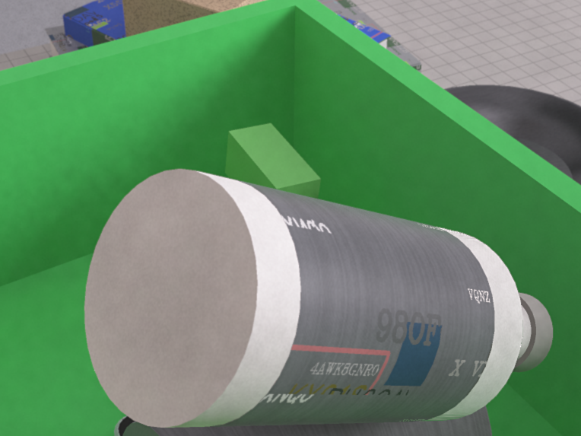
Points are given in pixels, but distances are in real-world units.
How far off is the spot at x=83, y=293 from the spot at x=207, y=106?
My estimate is 12 centimeters.

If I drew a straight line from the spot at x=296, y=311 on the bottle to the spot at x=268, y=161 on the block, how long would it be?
approx 23 centimeters

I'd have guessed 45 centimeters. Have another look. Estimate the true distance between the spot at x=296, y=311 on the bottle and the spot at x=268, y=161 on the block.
approx 23 centimeters

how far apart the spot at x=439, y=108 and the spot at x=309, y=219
Close to 22 centimeters.

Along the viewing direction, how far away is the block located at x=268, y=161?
Approximately 47 centimeters.

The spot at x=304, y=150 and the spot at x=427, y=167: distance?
roughly 12 centimeters

